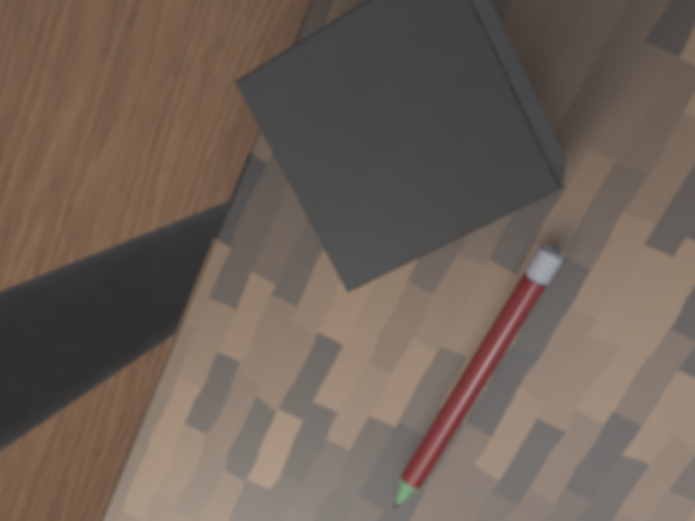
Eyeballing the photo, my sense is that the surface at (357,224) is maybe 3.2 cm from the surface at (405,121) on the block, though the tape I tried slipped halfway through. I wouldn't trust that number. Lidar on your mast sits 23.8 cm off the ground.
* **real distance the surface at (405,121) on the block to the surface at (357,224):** 2.7 cm.
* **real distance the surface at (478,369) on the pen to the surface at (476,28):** 11.1 cm.
